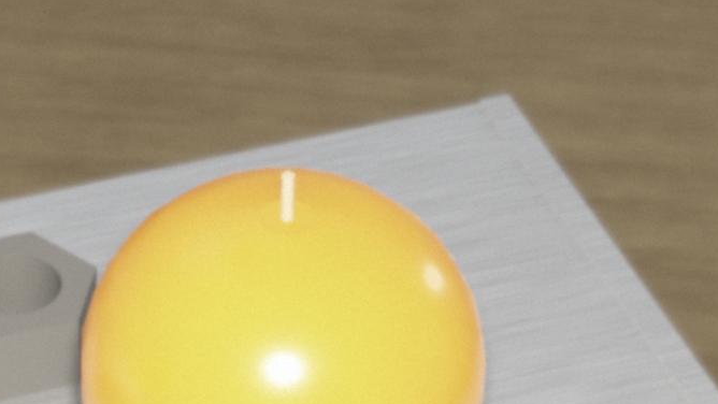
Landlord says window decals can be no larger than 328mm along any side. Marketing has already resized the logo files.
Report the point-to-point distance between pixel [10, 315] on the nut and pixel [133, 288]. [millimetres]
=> Approximately 71mm.
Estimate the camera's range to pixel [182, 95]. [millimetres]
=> Approximately 3389mm.
